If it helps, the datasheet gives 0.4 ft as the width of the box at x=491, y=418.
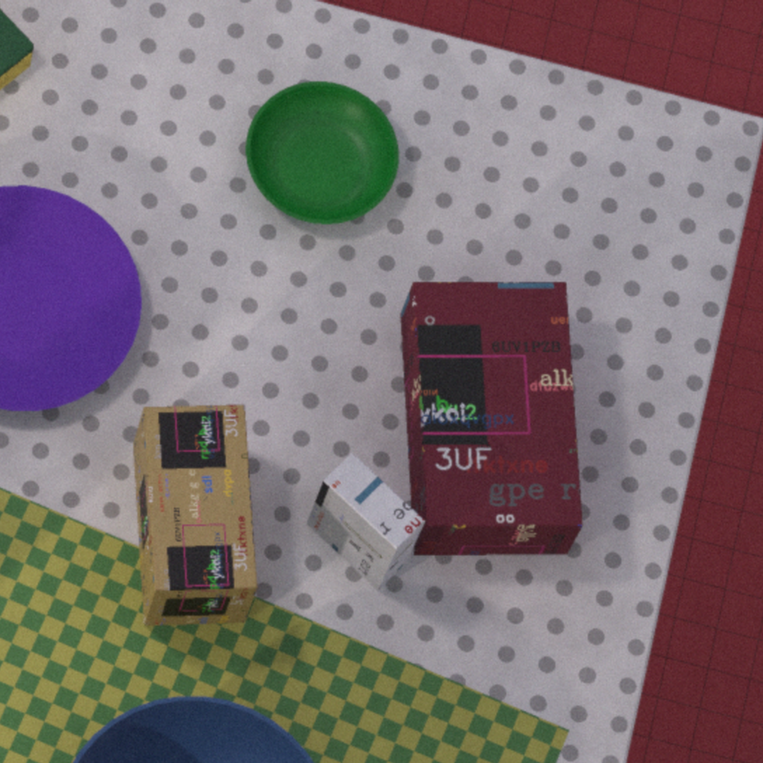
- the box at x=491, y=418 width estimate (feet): 0.4
